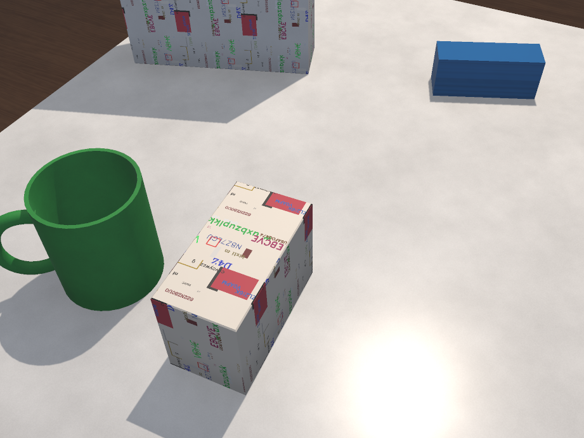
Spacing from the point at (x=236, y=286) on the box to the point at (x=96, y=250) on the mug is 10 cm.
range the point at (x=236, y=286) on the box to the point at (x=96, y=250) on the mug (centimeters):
10
